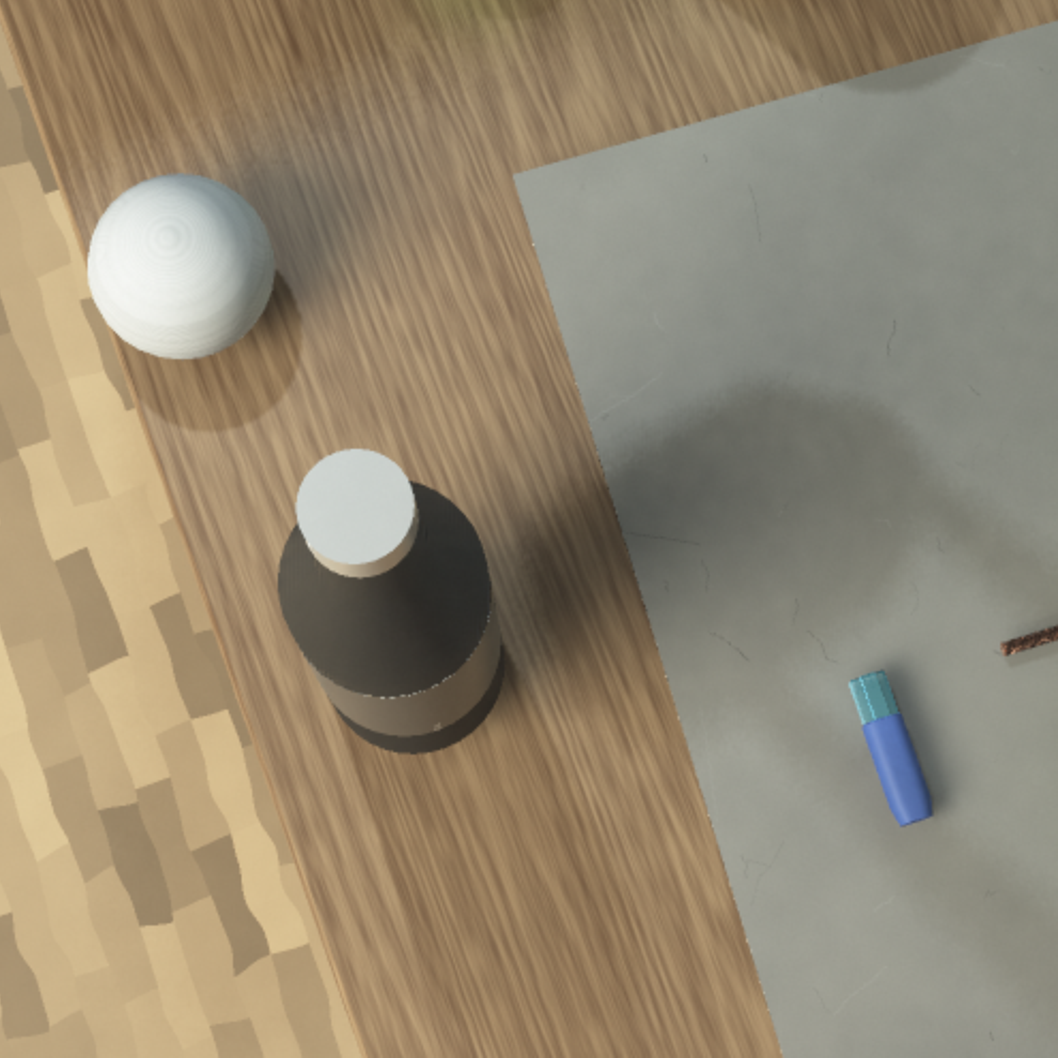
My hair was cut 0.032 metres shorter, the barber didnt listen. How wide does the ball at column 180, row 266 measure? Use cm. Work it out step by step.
Distance from the camera: about 94.7 cm
Opposite edges: (88, 266), (274, 266)
Apparent size = 274 - 88 = 186 px
Focal length: about 2900 px
Physical size = distance from the camera * apparent size / focal length = 94.7 * 186 / 2900 = 6.1 cm
